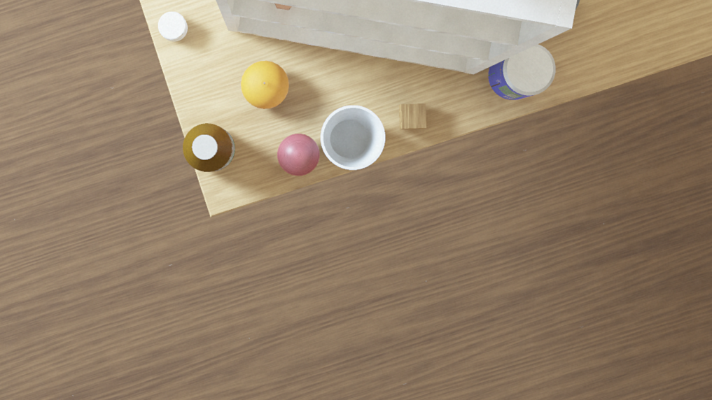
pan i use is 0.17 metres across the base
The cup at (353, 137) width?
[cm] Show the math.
Depth: about 163.7 cm
Edge pixels: (320, 137), (384, 137)
Size in pixels = 384 - 320 = 64 px
Focal length: about 1250 px
Physical size = depth * size in pixels / focal length = 163.7 * 64 / 1250 = 8.4 cm
